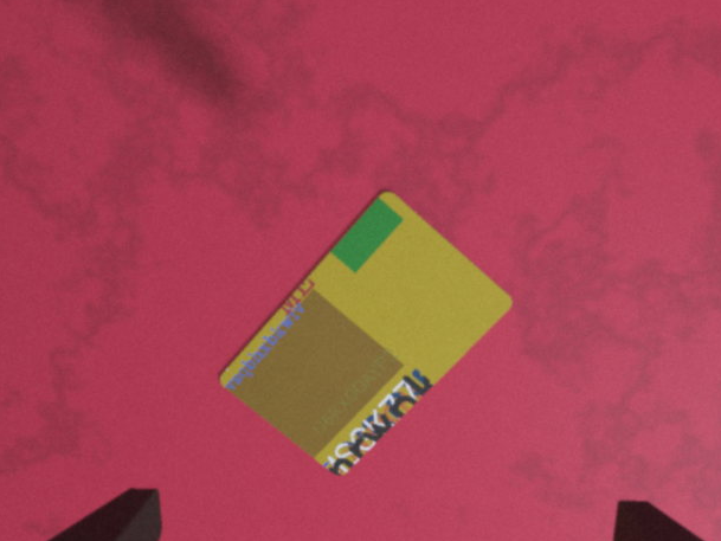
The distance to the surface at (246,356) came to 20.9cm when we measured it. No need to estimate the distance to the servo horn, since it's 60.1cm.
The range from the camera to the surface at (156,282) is 20.6cm.
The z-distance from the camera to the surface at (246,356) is 20.9cm.
